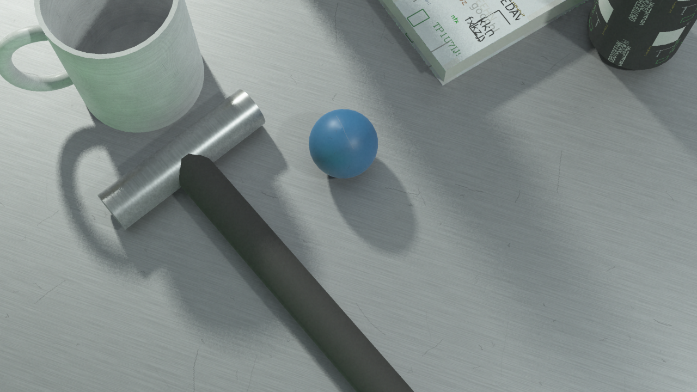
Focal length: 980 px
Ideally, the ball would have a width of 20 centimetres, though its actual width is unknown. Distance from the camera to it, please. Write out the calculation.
Physical size ≈ 4.2 cm
Edges: (309, 143), (377, 143)
Size in pixels = 377 − 309 = 68 px
Depth = focal length × physical size / size in pixels = 980 × 4.2 / 68 = 60.5 cm
